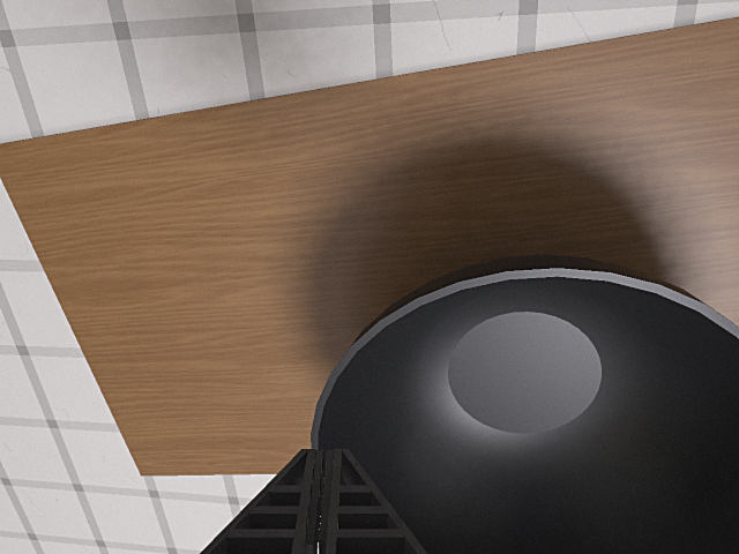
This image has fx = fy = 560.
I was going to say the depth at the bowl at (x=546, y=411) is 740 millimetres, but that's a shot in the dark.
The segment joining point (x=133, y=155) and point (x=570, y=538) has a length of 280 millimetres.
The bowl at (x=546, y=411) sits 283 millimetres from the camera.
